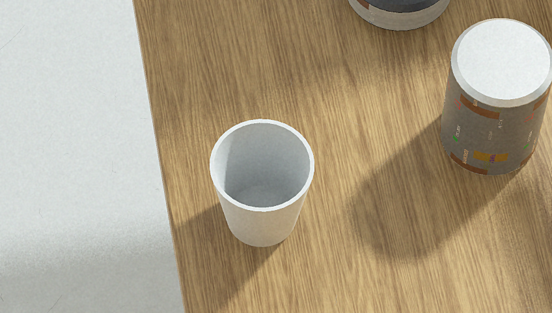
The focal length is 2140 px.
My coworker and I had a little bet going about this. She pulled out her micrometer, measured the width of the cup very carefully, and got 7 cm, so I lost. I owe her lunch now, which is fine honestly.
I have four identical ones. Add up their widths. 28 cm.
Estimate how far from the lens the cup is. 156 cm.
